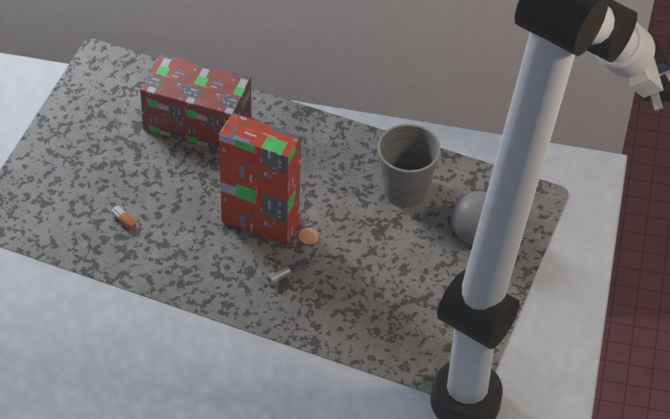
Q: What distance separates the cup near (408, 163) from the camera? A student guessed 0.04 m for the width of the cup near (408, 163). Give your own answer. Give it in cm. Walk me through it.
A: True size ≈ 7.1 cm
Endpoints: (378, 155), (433, 173)
Size in the image = √((433 - 378)² + (173 - 155)²) = 58 px
Focal length ≈ 2040 px
Distance from the camera = focal length · true size / size in the image = 2040 · 7.1 / 58 = 249.7 cm
